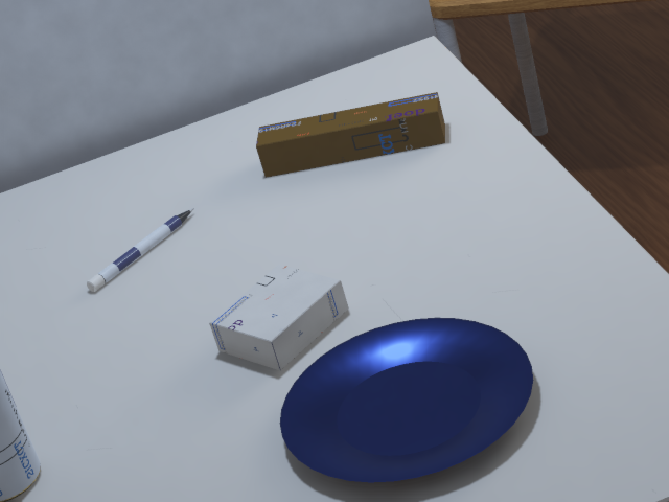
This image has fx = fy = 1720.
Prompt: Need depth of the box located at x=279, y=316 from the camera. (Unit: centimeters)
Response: 151 centimetres

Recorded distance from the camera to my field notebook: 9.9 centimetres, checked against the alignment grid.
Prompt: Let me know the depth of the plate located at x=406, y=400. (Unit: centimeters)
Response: 142 centimetres

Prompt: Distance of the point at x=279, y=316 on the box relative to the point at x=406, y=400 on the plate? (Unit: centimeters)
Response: 16 centimetres

